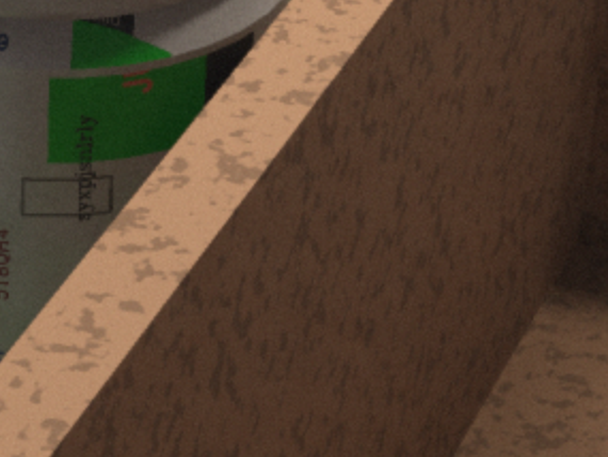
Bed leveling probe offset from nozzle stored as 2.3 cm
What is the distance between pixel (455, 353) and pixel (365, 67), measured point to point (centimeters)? Straight line: 10.6 cm.
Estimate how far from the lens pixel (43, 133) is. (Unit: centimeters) Estimated at 47 cm.
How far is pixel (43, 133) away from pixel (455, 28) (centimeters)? Looks like 6.9 cm.
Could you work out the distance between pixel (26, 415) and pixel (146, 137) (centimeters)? Somewhere around 10.1 cm.
